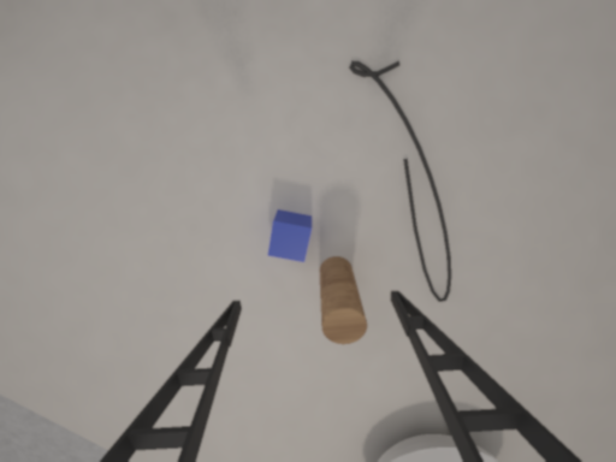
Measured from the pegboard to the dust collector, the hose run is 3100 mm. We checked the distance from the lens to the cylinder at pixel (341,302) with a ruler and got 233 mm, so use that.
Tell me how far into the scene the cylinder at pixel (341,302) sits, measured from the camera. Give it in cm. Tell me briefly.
23.3cm.
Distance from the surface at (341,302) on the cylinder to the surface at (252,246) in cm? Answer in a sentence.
I get 12.7cm.
